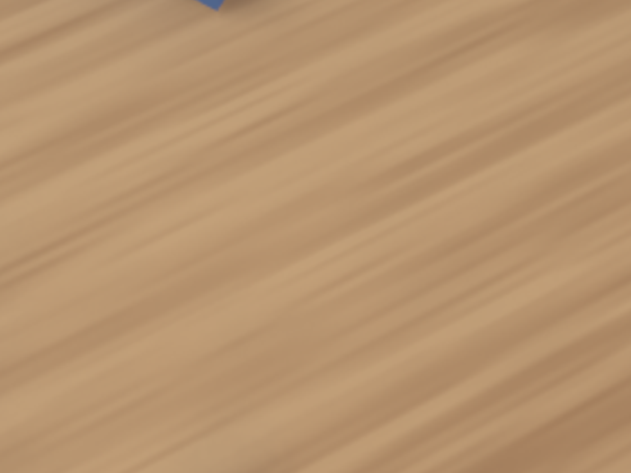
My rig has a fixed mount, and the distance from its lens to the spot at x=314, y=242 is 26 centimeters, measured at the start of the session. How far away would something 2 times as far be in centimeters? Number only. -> 52
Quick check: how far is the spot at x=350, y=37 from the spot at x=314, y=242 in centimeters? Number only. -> 5.1
